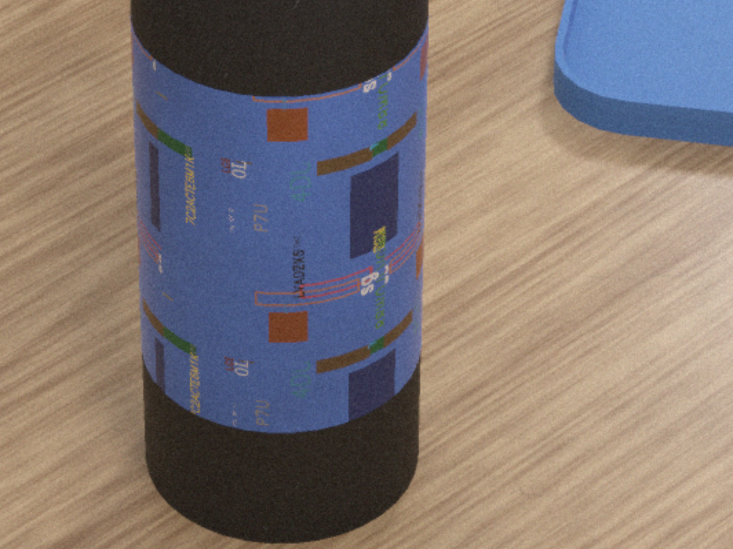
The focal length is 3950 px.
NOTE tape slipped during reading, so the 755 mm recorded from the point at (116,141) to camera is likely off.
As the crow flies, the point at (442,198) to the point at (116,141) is 104 mm.
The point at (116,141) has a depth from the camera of 1211 mm.
